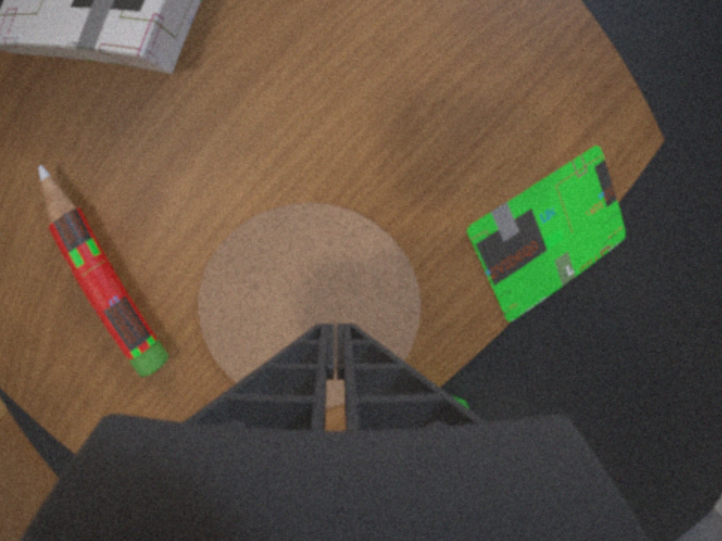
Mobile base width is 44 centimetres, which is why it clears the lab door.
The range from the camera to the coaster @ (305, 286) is 14.8 centimetres.
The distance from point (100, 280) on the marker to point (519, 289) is 18.7 centimetres.
